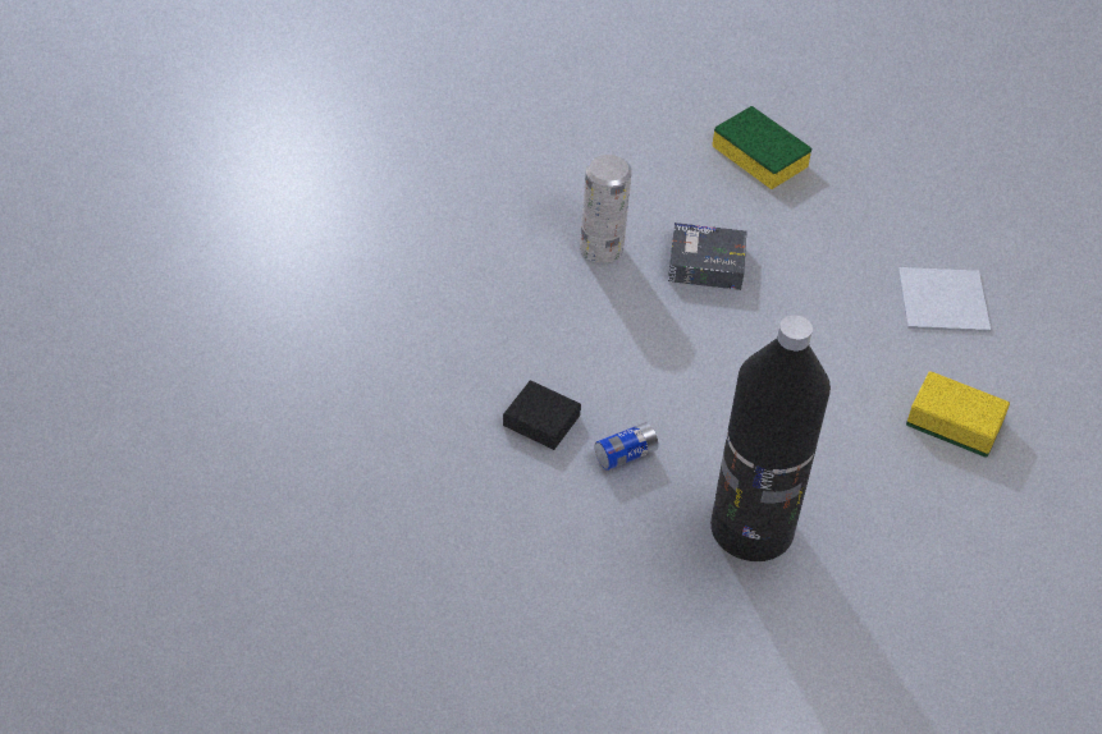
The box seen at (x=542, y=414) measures 0.07 metres across.
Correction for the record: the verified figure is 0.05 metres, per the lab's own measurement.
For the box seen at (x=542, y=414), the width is 0.05 metres.
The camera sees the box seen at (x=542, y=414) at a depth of 1.35 metres.
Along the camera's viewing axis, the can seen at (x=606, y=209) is 1.44 metres out.
